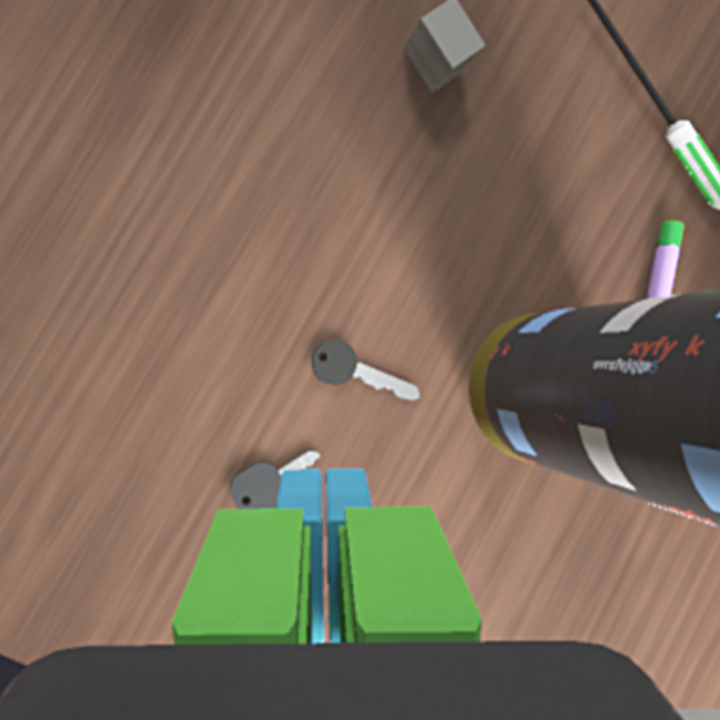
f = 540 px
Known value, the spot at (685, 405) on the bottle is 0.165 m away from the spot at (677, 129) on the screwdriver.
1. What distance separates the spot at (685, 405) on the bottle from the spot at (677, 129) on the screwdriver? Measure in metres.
0.165
